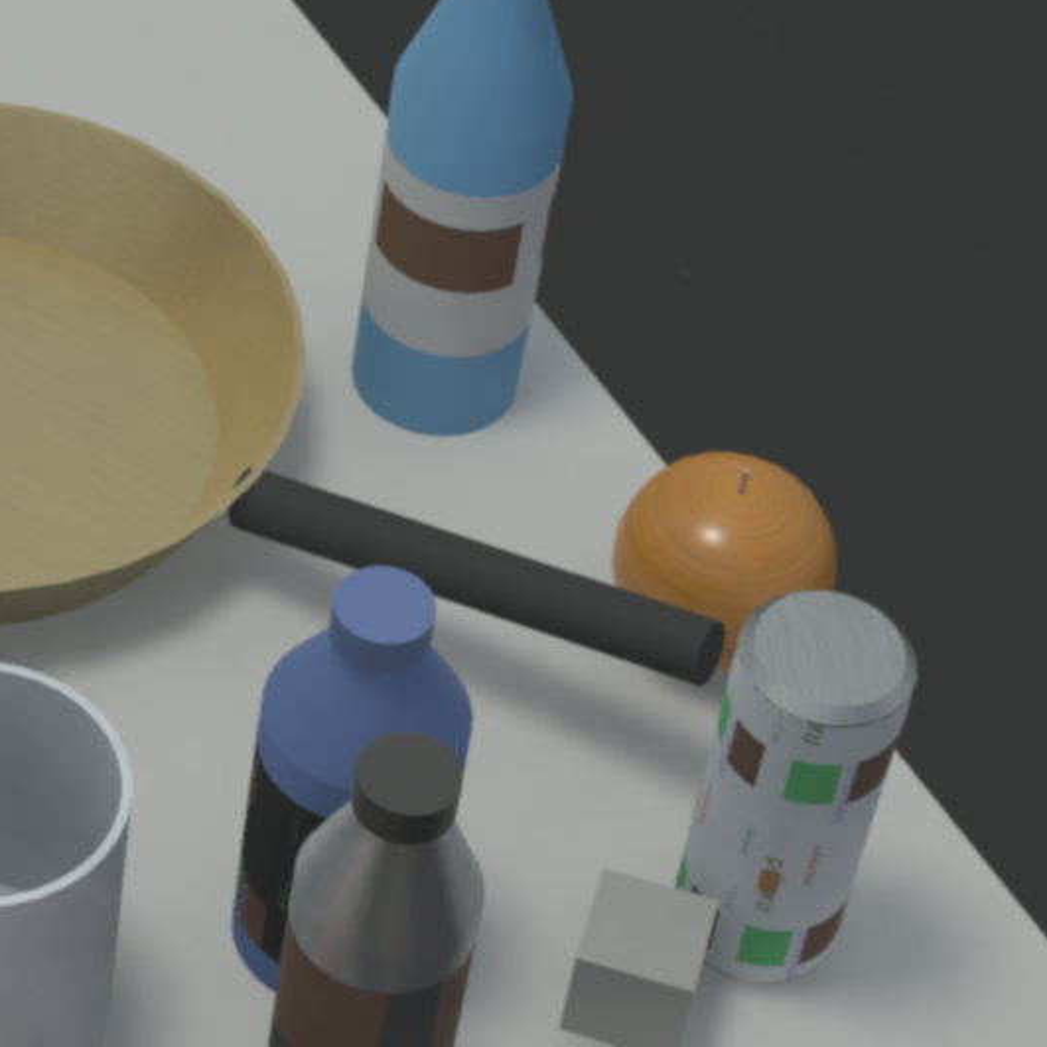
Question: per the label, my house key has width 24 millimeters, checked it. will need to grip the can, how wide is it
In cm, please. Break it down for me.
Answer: Depth ~ 123.6 cm
Edges: (706, 763), (874, 809)
Span in the image = sqrt((874 - 706)**2 + (809 - 763)**2) = 174 px
Focal length ~ 4100 px
Physical span = depth * span in the image / focal length = 123.6 * 174 / 4100 = 5.2 cm
